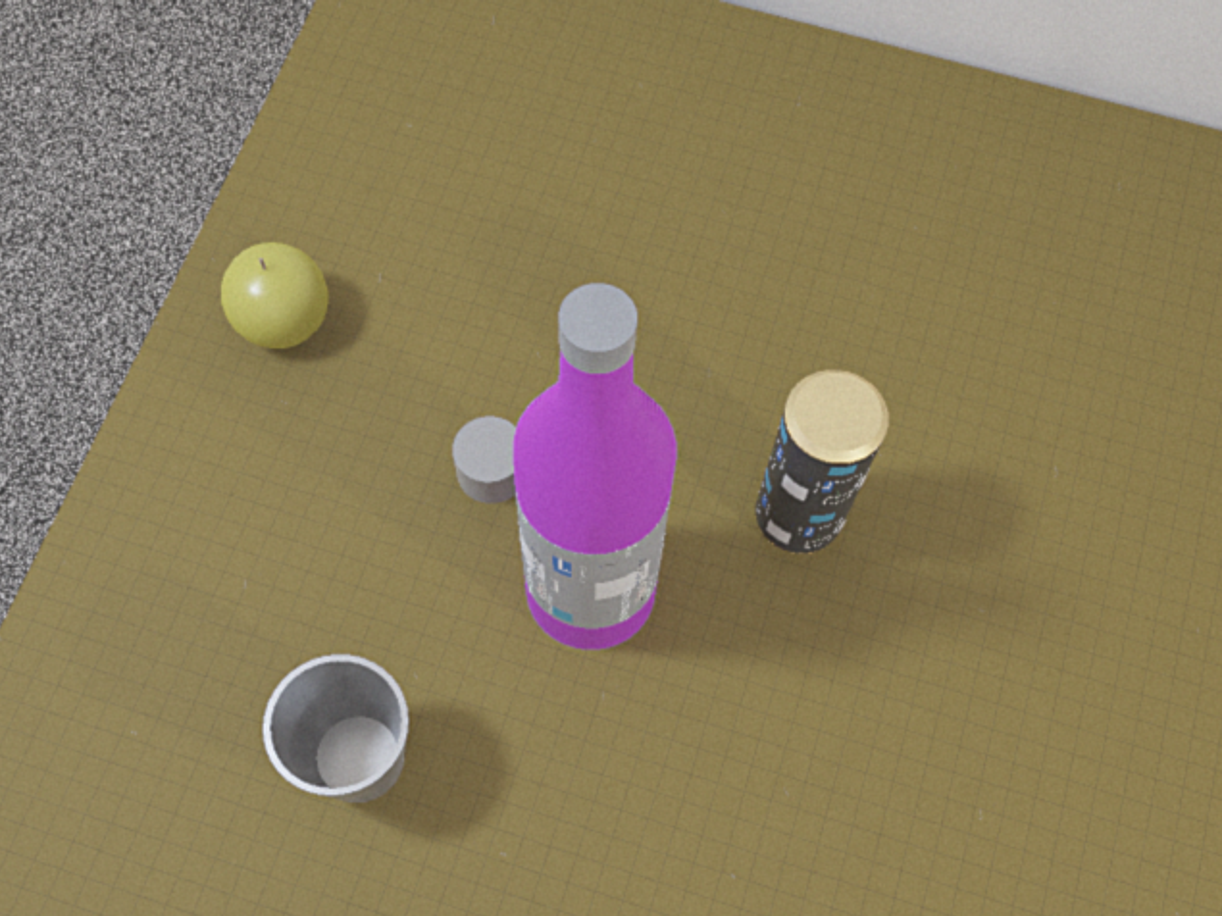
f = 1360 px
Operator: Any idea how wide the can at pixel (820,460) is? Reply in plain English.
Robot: I'd put it at 0.051m.
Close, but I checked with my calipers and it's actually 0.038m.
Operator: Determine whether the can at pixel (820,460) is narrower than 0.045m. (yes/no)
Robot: Yes
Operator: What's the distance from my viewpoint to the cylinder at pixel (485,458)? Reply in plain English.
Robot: The camera is 0.593m from the cylinder at pixel (485,458).
